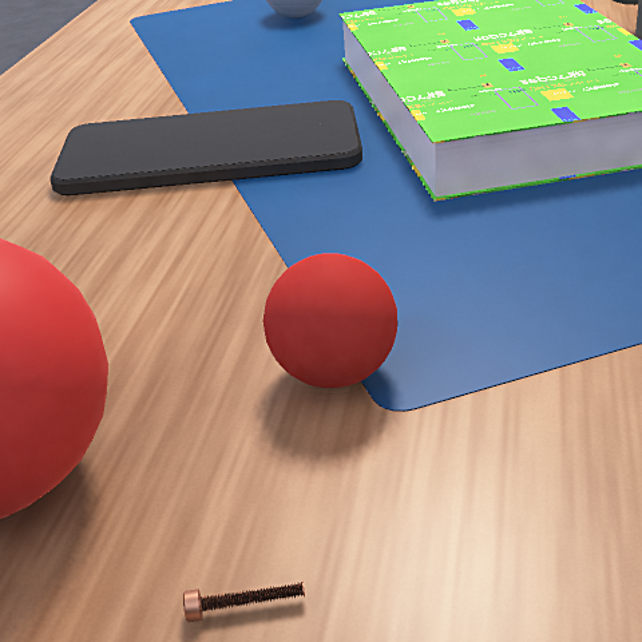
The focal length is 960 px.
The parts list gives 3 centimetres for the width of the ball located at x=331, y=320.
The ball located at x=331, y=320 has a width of 3 centimetres.
